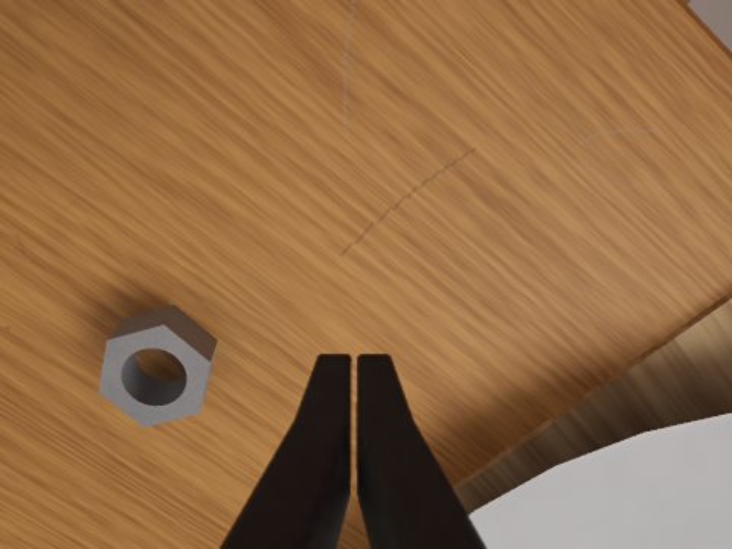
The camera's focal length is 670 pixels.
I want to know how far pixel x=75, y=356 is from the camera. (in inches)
The depth is 7 inches.

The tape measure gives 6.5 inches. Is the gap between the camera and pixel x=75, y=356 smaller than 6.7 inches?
Yes.

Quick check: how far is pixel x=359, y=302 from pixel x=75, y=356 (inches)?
It comes to 2.8 inches.

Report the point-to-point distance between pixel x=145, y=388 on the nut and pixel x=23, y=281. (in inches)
It comes to 1.5 inches.

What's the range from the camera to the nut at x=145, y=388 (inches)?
6.4 inches.

